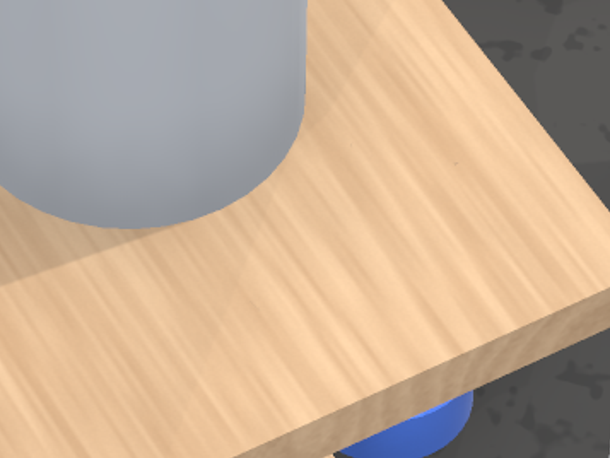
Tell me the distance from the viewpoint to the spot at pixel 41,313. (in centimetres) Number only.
91.1
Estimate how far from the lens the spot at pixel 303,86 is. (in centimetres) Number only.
93.7
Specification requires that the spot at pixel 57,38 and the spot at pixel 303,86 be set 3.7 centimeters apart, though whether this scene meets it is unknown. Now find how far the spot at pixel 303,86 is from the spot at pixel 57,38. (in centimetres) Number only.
7.5
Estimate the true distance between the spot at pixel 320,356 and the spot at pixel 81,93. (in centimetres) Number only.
7.4
